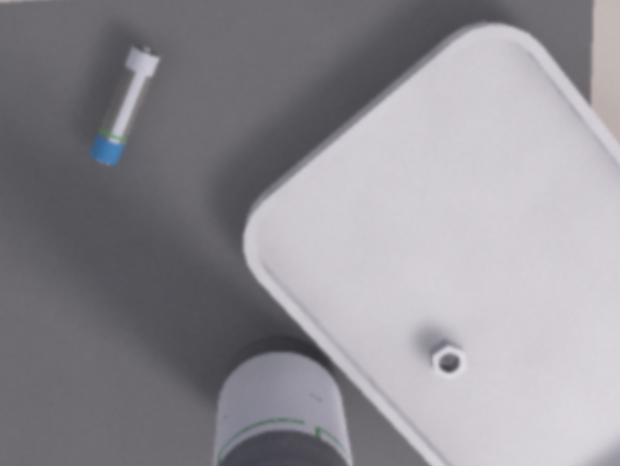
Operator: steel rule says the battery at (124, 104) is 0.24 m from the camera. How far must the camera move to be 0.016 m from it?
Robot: 0.224 m
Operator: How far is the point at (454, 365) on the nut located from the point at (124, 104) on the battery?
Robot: 0.123 m
